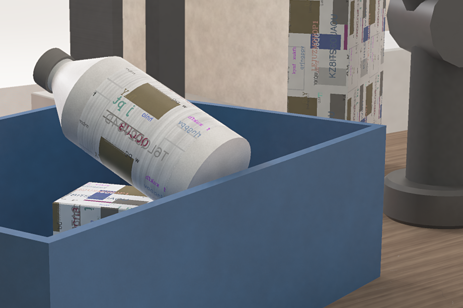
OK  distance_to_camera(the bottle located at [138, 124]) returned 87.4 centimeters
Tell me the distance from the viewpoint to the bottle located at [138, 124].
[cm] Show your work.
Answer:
Depth = 87.4 cm, as given
Answer: 87.4 cm
